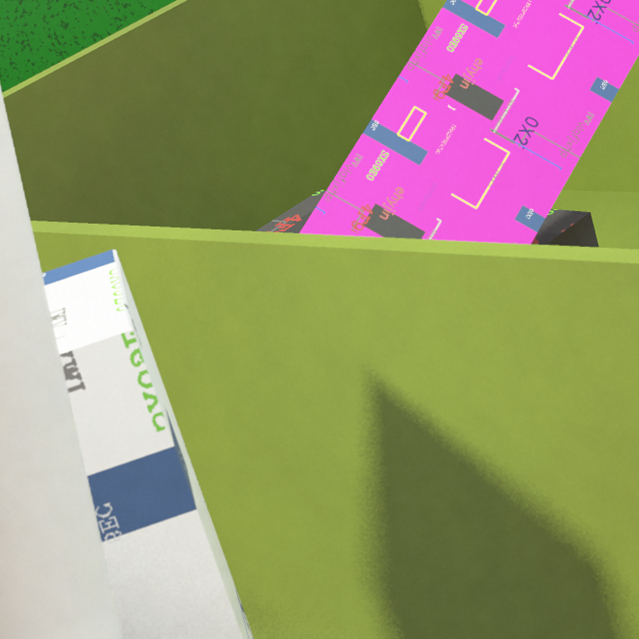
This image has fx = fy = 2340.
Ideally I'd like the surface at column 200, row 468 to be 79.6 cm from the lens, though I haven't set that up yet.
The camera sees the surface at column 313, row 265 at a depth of 74.2 cm.
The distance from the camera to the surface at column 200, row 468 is 83.9 cm.
